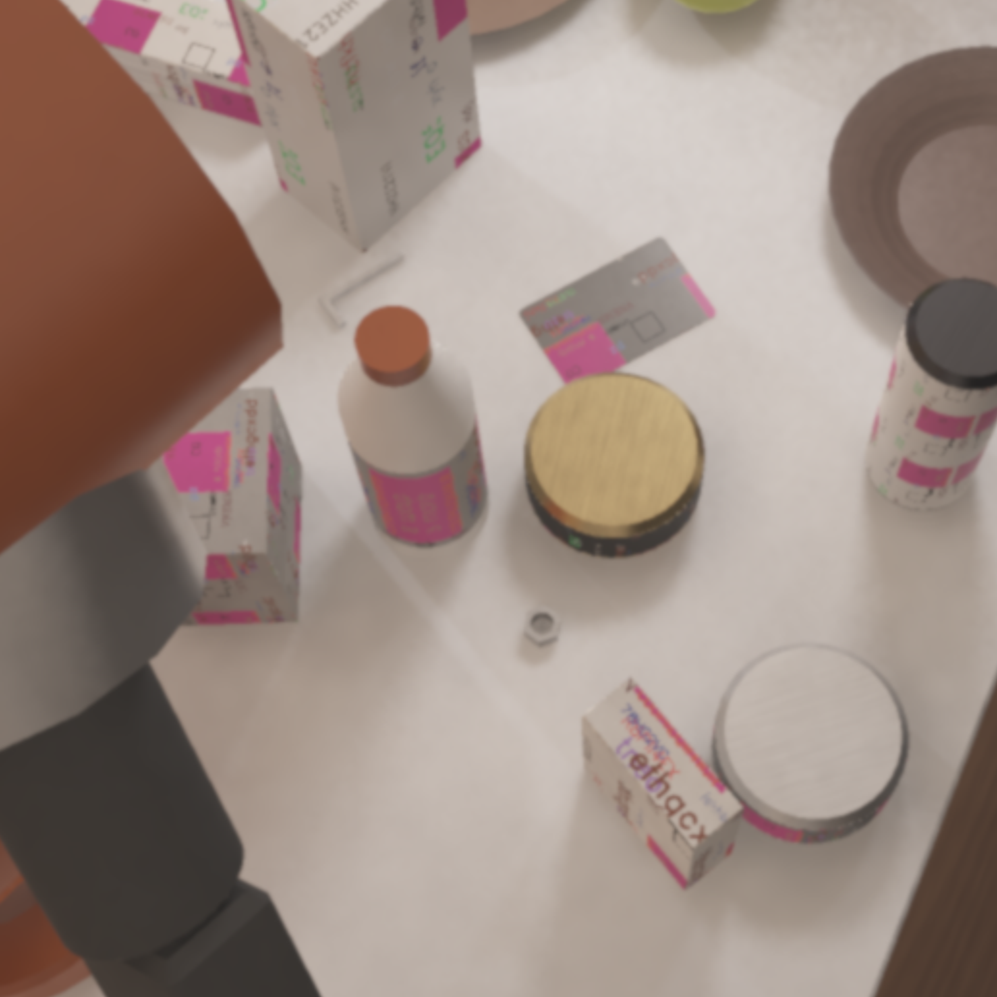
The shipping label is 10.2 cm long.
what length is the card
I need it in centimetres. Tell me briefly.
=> The overall length of the card works out to 8.6 cm.
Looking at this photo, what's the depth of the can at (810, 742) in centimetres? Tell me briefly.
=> The z-distance from the camera to the can at (810, 742) is 77.6 cm.
